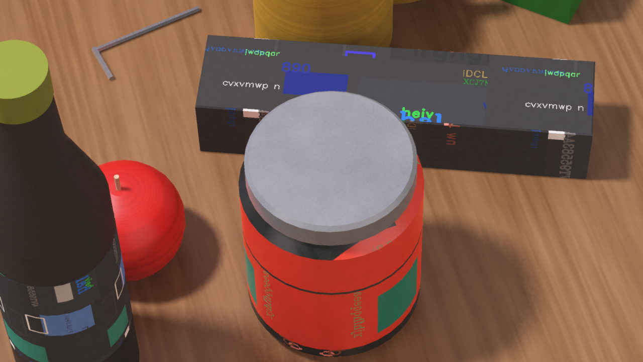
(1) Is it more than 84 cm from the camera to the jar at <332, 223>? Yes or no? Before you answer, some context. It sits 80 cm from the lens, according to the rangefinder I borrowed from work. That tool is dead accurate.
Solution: No.
